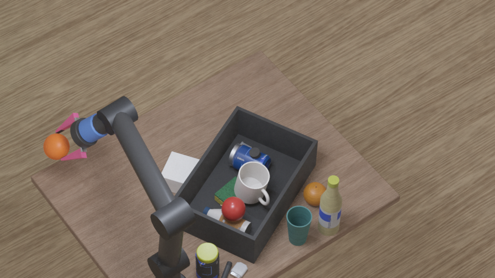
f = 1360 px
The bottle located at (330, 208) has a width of 0.06m.
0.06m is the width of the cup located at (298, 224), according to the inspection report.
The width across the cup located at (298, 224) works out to 0.06m.
